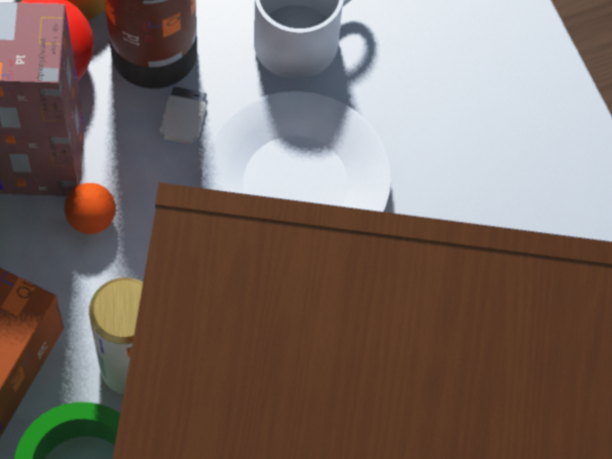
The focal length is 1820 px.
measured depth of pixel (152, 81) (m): 1.559
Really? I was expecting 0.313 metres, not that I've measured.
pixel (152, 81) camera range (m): 1.559
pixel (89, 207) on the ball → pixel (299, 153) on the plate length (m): 0.189
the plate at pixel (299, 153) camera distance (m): 1.548
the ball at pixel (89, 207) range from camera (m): 1.48
